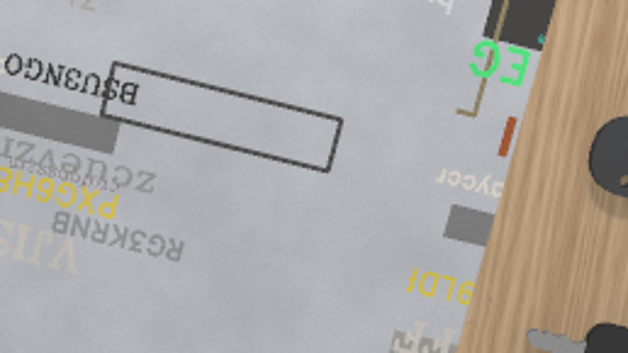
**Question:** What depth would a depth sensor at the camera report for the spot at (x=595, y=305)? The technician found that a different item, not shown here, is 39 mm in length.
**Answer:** I'd estimate 388 mm.

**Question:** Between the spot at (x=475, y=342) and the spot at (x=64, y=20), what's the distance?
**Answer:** roughly 171 mm

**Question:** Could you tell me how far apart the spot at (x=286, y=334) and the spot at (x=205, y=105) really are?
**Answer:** Around 81 mm, point to point.

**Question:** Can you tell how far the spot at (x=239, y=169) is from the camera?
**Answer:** 370 mm or so.

